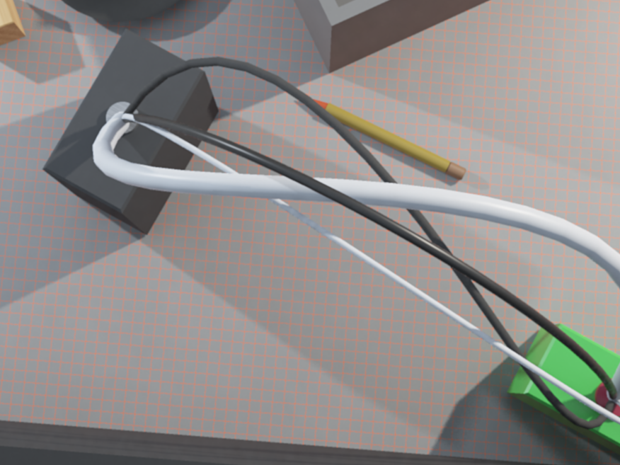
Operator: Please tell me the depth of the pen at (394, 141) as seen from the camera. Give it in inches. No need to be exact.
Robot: 34
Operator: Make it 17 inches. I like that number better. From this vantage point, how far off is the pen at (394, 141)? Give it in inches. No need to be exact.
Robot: 34
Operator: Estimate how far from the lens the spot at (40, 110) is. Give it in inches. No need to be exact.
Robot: 35
